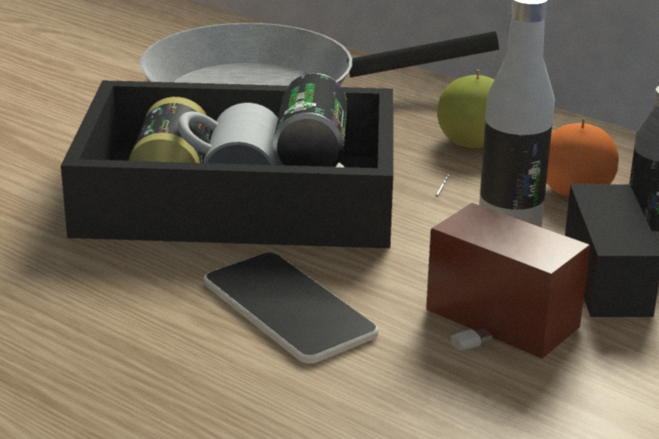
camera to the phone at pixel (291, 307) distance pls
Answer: Maybe 113.2 cm.
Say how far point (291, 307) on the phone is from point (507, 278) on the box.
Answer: Approximately 18.5 cm.
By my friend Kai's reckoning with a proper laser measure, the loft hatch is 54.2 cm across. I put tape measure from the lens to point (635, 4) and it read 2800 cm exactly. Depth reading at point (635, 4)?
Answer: 2800 cm can't be right. It looks like about 166.2 cm.
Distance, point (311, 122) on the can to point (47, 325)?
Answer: It's about 30.8 cm.
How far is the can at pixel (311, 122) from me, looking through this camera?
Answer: About 124.2 cm.
